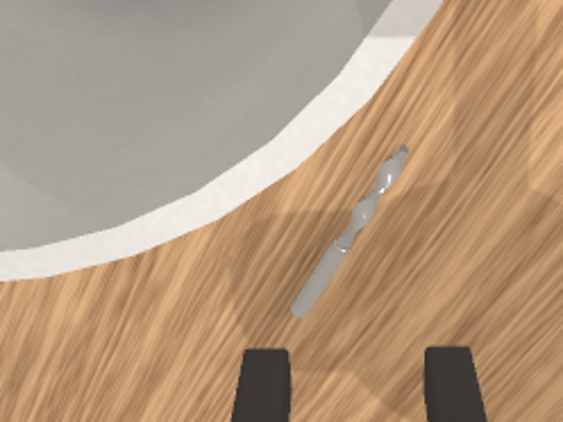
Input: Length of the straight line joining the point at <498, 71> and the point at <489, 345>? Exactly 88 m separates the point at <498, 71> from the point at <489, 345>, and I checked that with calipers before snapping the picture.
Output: That 88 m doesn't fit this picture. I'd estimate 88 millimetres.
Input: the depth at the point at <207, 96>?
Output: 73 millimetres
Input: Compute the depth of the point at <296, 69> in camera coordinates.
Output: 58 millimetres
